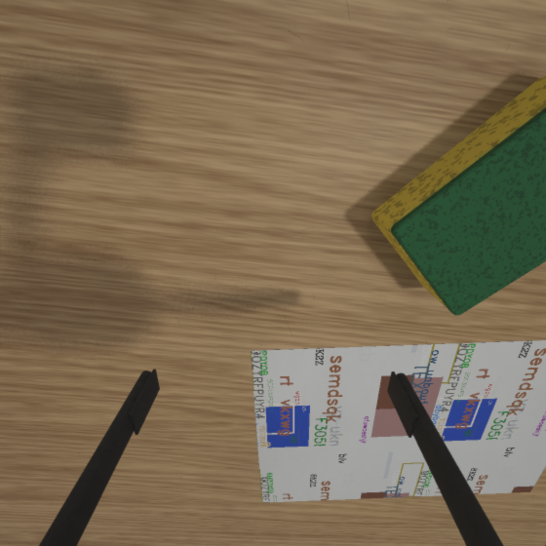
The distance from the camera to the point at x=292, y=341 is 0.224 m.
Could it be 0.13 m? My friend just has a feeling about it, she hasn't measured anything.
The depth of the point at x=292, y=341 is 0.224 m.
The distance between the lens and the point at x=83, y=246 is 0.188 m.
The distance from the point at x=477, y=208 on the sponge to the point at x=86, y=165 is 0.216 m.
